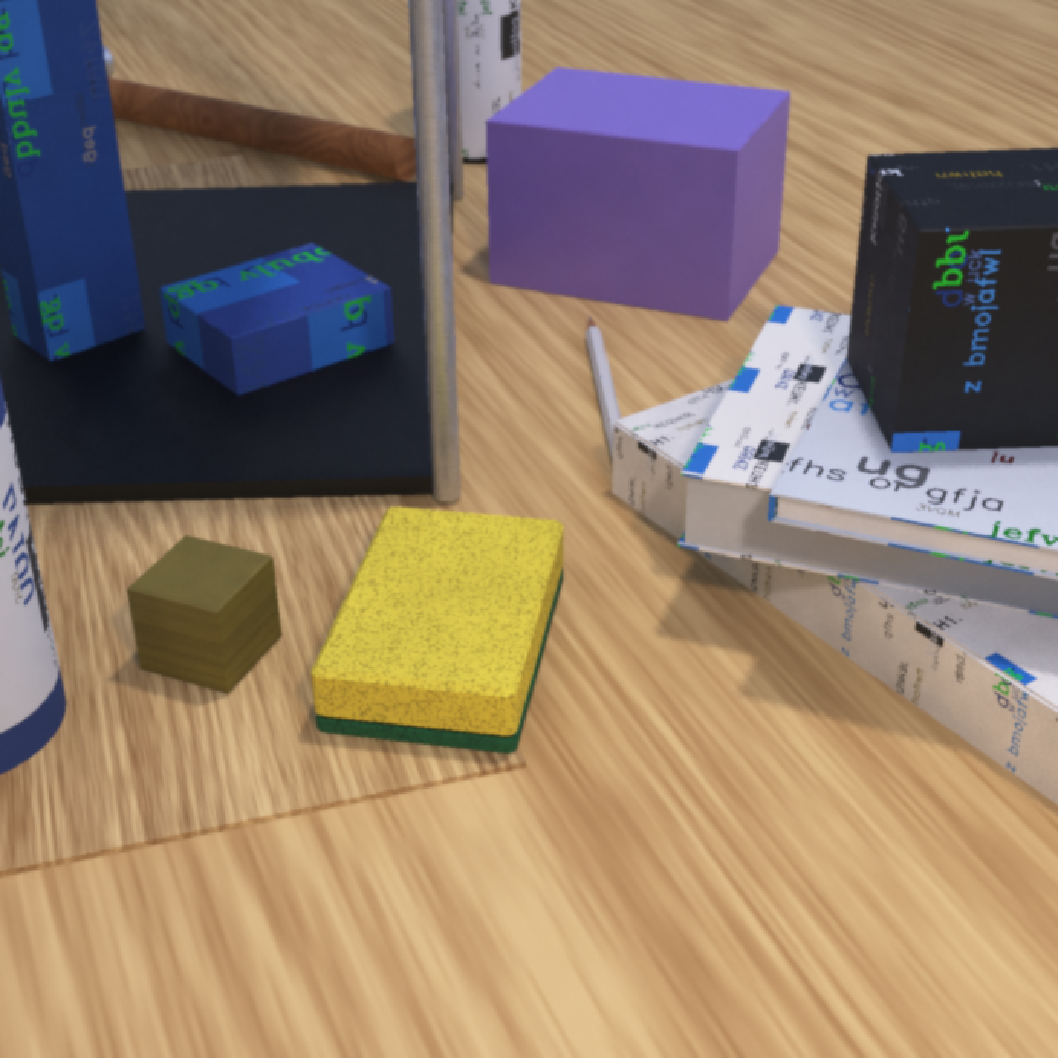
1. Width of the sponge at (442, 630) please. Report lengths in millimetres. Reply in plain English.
About 68 mm across.
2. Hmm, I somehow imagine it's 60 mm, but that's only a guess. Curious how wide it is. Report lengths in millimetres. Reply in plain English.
It's about 68 mm across.
